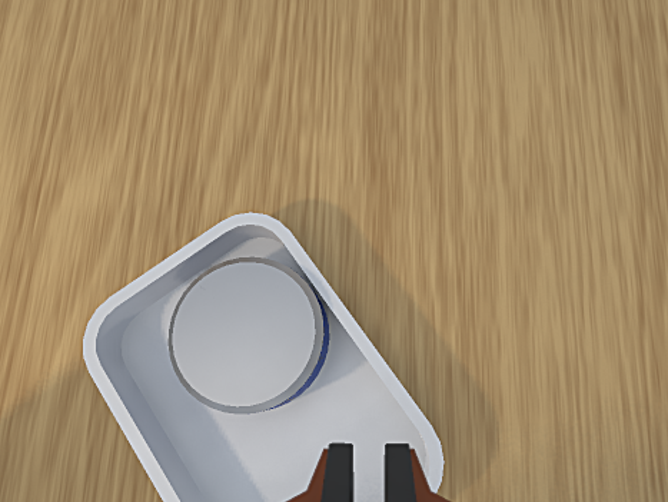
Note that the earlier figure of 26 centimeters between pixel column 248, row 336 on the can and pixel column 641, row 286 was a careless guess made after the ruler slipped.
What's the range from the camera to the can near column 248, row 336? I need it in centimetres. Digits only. 27
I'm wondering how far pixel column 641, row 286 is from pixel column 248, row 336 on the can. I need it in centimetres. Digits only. 24
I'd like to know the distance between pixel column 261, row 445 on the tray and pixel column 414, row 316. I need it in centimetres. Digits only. 12
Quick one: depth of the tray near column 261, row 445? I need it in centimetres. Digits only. 28
